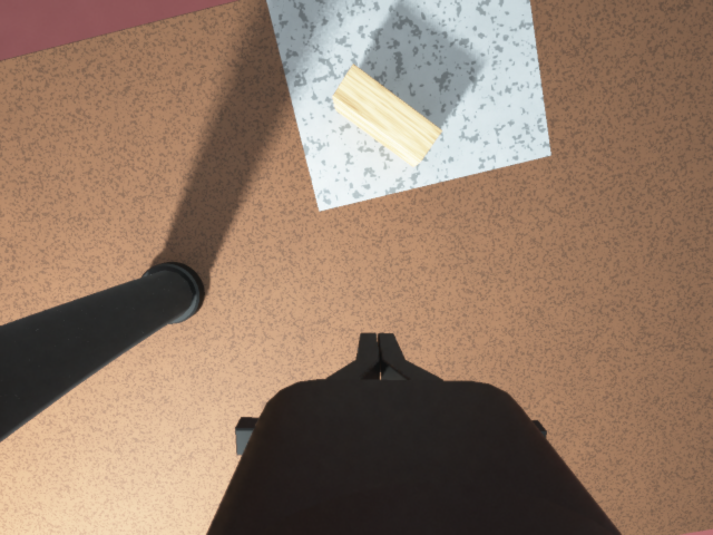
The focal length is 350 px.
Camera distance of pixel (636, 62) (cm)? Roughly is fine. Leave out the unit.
46

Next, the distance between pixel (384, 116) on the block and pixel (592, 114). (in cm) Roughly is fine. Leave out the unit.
29

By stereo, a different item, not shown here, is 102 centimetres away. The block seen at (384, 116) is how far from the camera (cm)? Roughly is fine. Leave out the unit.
42

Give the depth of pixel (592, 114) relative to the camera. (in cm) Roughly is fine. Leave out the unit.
47

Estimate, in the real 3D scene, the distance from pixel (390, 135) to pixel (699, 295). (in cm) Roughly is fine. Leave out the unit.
51

